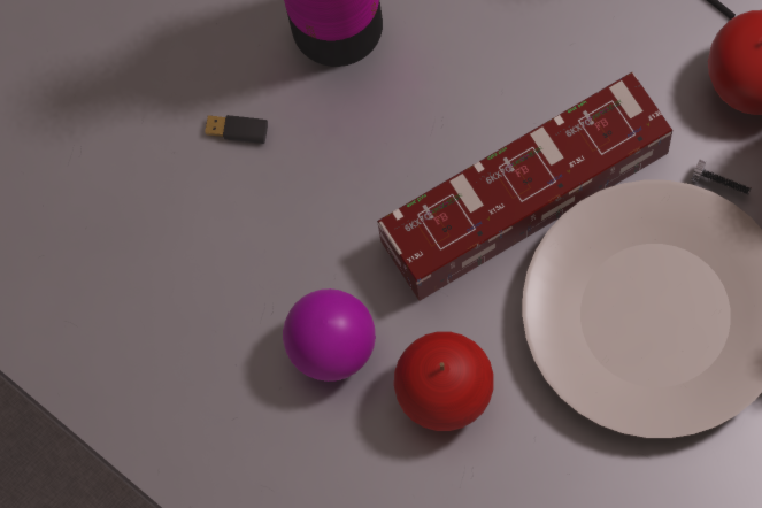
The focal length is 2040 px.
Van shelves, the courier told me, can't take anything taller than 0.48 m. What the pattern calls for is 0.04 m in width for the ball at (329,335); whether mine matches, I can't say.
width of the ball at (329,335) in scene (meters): 0.06
